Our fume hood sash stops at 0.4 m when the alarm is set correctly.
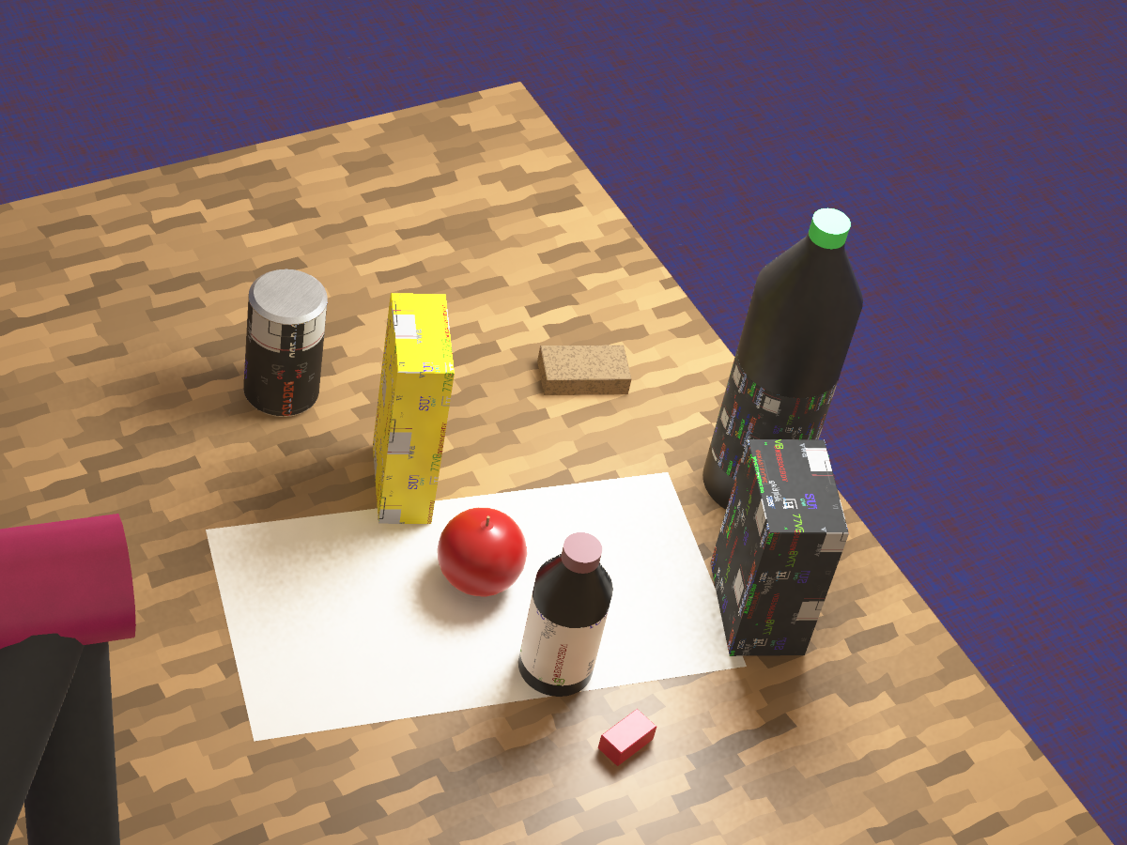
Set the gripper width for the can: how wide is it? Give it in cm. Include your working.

Depth ≈ 190.2 cm
Edge pixels: (246, 341), (322, 345)
Size in pixels = sqrt((322 - 246)^2 + (345 - 341)^2) = 76 px
Focal length ≈ 2250 px
True size = depth * size in pixels / focal length = 190.2 * 76 / 2250 = 6.4 cm
